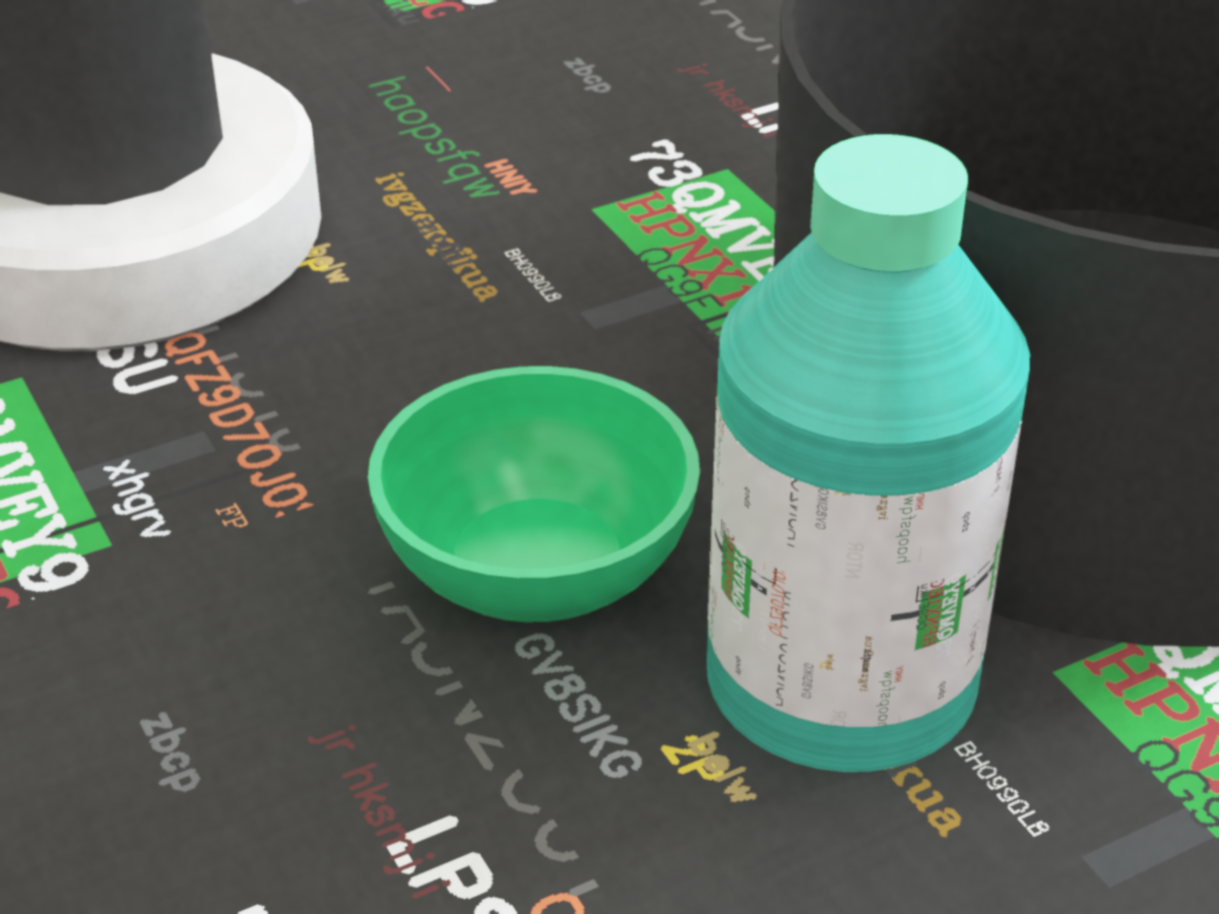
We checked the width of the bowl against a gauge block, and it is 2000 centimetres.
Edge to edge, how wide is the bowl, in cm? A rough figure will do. 2000 centimetres can't be right. It looks like about 8 centimetres.
